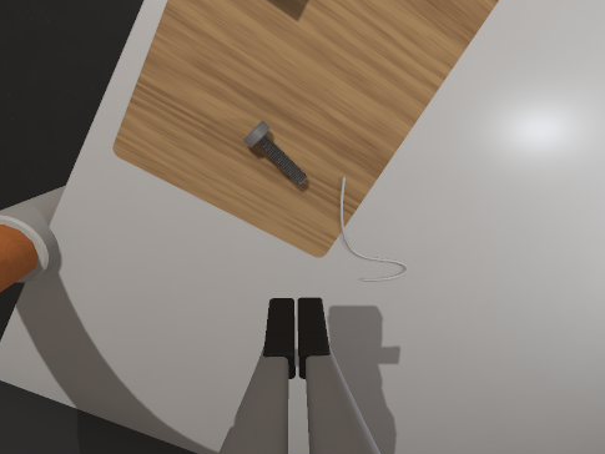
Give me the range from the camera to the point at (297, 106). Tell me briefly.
32.1 centimeters.
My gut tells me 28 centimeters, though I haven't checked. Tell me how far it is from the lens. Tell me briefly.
That's 32.1 centimeters.
